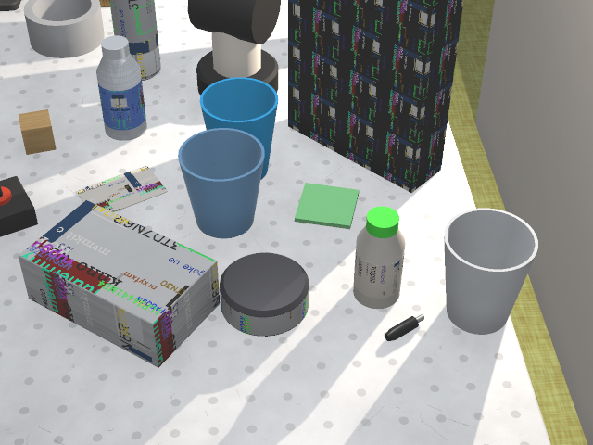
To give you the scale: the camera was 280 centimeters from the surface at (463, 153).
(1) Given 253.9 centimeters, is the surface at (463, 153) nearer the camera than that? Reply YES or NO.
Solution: NO
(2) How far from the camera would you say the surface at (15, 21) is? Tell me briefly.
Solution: The depth is 157.9 centimeters.
